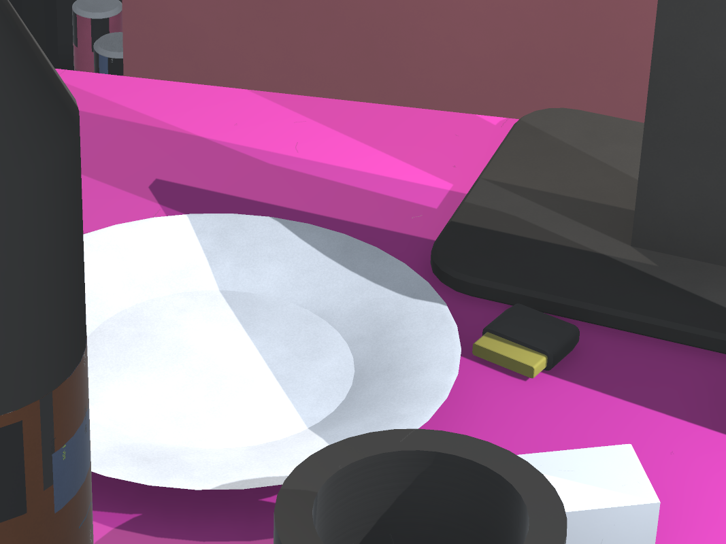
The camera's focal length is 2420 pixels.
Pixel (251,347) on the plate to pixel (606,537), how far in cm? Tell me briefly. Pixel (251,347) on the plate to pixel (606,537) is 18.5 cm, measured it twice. Based on your figure, 18.5 cm.
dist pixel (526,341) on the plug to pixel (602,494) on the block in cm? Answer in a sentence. It comes to 12.2 cm.
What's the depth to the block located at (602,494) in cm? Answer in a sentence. The depth is 89.8 cm.
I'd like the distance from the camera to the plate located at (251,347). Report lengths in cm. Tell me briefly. 100.5 cm.
